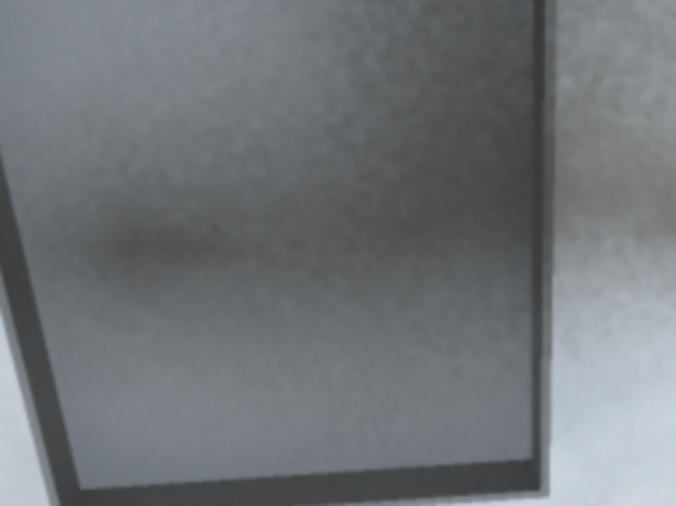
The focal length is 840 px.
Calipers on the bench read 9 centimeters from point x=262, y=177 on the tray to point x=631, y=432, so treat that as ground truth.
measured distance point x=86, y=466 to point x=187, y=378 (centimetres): 3
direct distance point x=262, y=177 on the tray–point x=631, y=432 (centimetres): 9
